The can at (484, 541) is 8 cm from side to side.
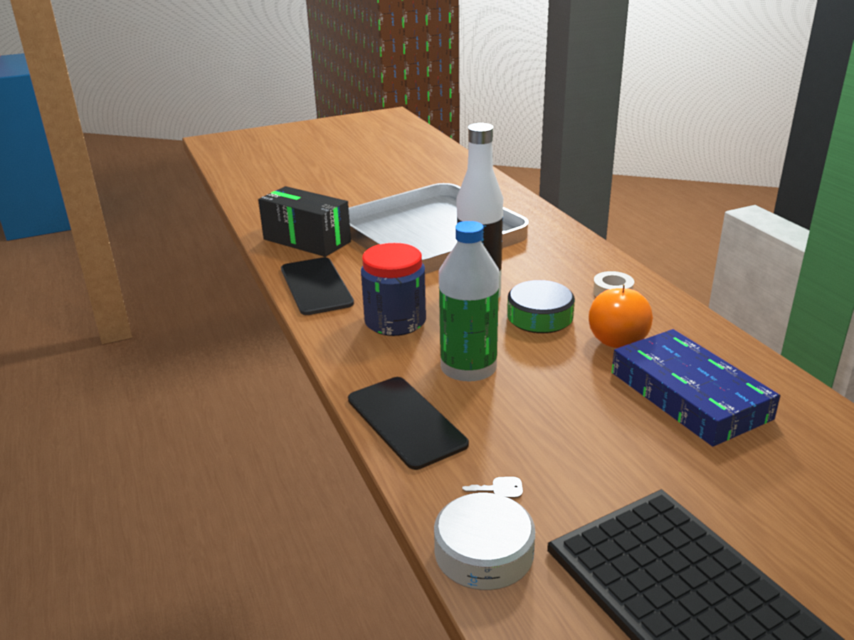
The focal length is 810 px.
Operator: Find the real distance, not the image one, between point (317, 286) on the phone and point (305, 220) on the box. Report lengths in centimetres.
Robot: Going straight from point (317, 286) on the phone to point (305, 220) on the box covers 13.2 cm.
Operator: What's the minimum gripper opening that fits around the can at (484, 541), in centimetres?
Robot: Edge to edge, the can at (484, 541) spans 8 cm.
